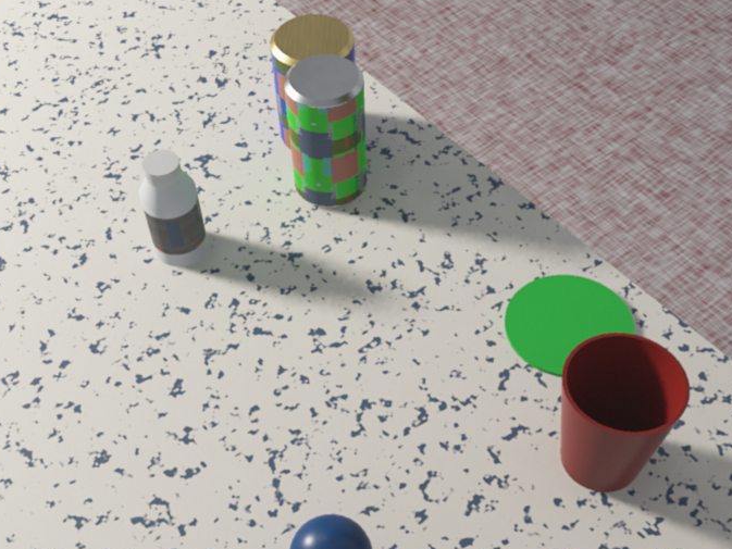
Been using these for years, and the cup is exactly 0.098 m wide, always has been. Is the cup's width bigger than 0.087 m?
Yes.
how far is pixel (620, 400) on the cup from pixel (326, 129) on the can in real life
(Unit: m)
Roughly 0.379 m.
